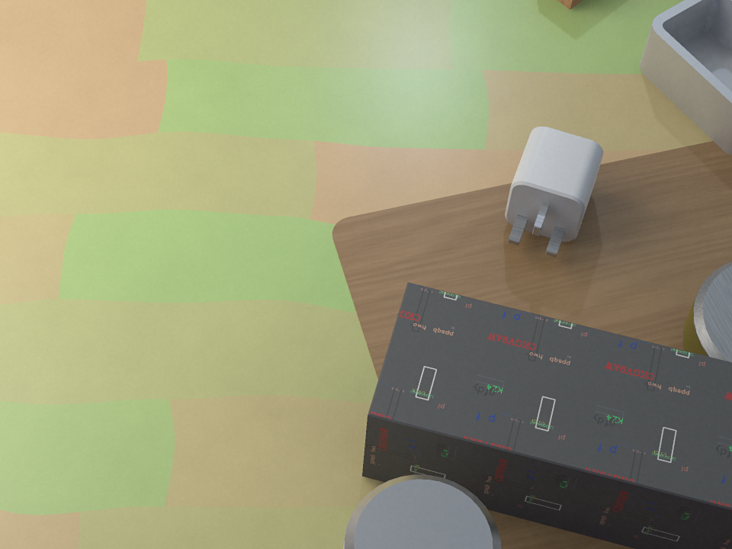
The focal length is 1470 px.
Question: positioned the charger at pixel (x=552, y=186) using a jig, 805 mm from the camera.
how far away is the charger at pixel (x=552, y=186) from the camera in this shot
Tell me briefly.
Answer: The camera is 805 mm from the charger at pixel (x=552, y=186).

